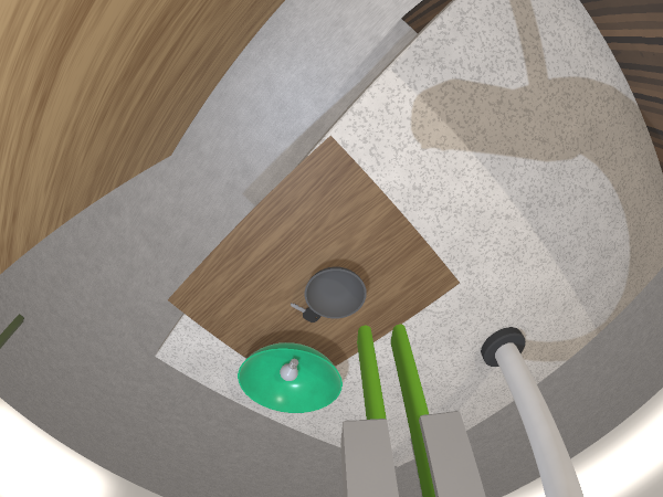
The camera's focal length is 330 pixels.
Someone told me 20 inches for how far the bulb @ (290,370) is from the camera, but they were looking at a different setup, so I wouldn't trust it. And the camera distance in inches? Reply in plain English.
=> The camera is separated from the bulb @ (290,370) by 22 inches.
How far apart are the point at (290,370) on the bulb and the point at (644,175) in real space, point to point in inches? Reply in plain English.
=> In the real scene, the point at (290,370) on the bulb and the point at (644,175) are separated by 29 inches, point to point.
